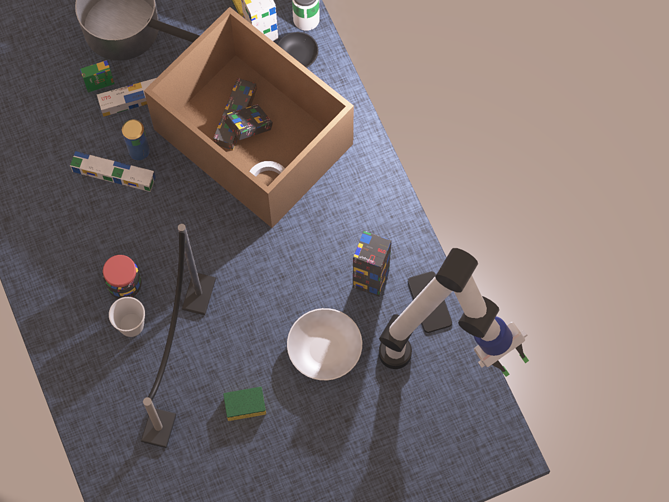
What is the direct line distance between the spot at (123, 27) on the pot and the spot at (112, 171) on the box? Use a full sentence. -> Between the spot at (123, 27) on the pot and the spot at (112, 171) on the box, the distance is 0.42 m.
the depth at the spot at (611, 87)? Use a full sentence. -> Relative to the camera, the spot at (611, 87) sits at a depth of 5.08 m.
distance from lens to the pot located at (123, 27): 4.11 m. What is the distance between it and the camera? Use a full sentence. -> The z-distance from the camera to the pot located at (123, 27) is 4.11 m.
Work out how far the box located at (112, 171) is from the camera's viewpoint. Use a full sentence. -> Along the camera's viewing axis, the box located at (112, 171) is 3.93 m out.
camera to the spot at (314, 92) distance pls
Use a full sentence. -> In camera coordinates, the spot at (314, 92) has a depth of 3.87 m.
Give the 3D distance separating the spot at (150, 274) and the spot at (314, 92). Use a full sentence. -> In the real scene, the spot at (150, 274) and the spot at (314, 92) are separated by 0.59 m, point to point.
